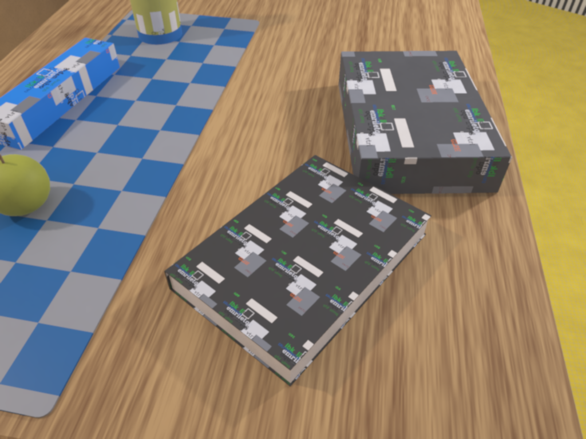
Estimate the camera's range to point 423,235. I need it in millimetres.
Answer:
That's 478 millimeters.
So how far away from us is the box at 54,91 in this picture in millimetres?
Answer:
588 millimeters or so.
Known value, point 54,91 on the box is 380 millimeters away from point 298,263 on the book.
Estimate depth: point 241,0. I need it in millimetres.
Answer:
The camera is 851 millimeters from point 241,0.
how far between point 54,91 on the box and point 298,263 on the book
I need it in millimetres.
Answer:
According to the information above, 380 millimeters.
